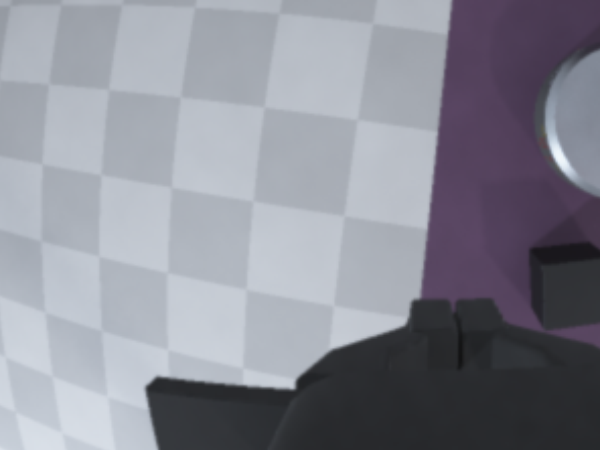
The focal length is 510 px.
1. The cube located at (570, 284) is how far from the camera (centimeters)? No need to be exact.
Roughly 24 cm
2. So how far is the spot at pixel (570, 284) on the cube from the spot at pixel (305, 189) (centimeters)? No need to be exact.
Roughly 16 cm
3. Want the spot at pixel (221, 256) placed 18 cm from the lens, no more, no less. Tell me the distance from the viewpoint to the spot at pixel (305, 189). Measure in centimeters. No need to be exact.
Roughly 30 cm
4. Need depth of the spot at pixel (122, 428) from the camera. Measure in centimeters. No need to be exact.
Roughly 37 cm
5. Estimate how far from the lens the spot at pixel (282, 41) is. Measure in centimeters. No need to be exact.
Roughly 28 cm
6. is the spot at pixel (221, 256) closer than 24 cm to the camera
No
